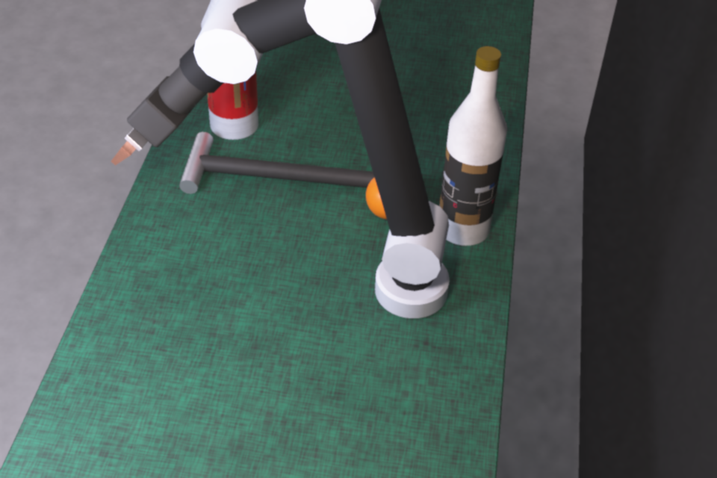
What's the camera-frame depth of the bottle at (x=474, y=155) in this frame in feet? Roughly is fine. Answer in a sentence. I'd estimate 4 ft.
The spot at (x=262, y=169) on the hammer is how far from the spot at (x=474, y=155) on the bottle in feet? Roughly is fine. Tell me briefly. Around 1 ft, point to point.
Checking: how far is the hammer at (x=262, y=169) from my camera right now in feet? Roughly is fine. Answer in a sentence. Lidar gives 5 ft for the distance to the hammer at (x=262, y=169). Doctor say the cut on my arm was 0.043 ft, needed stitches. The camera is 5 ft from the hammer at (x=262, y=169).
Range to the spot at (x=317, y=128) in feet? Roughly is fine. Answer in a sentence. That's 5 ft.
